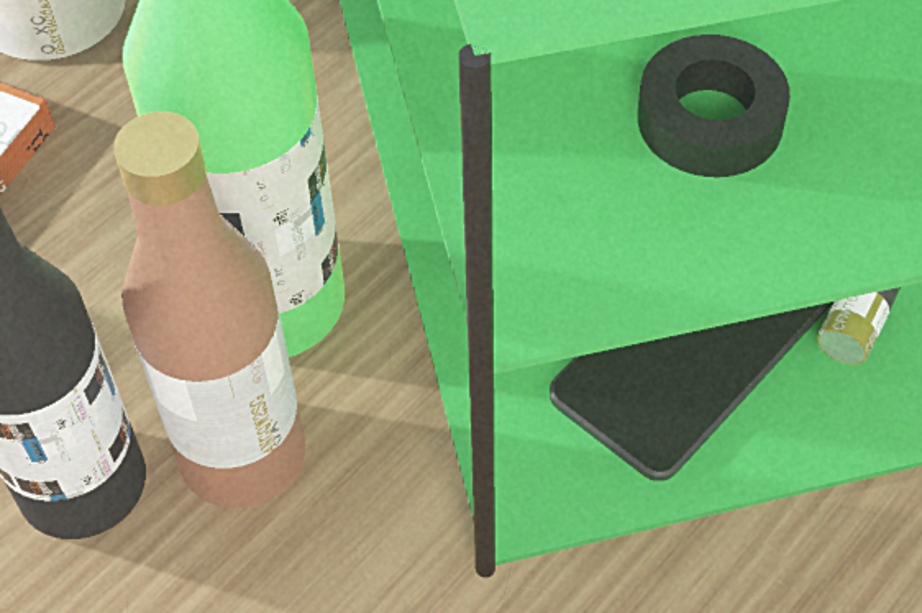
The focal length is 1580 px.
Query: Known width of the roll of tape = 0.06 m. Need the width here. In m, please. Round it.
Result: 0.06 m
